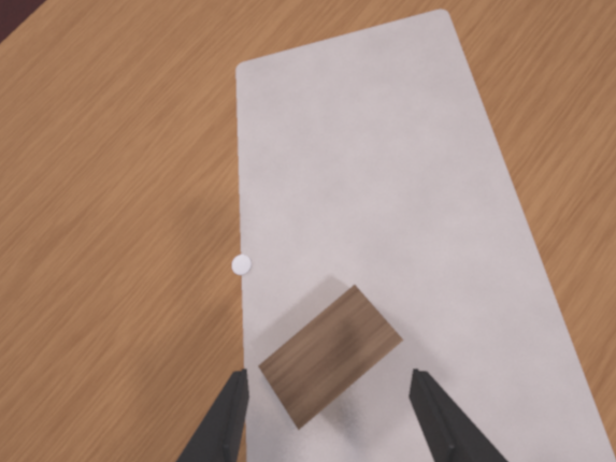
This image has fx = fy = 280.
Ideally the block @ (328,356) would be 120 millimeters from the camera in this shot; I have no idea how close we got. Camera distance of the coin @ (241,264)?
279 millimeters.
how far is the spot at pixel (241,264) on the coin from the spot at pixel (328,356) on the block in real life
130 millimeters.
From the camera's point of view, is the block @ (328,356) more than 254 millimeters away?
No.
